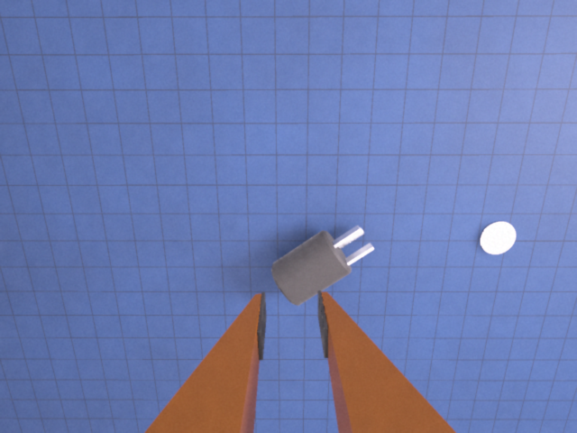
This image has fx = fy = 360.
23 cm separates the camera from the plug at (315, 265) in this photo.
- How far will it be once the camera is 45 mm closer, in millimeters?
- 185 mm
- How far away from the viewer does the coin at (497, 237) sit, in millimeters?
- 254 mm
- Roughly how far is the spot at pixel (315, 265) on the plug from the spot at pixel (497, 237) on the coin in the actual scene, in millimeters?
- 133 mm
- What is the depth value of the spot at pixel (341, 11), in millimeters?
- 213 mm
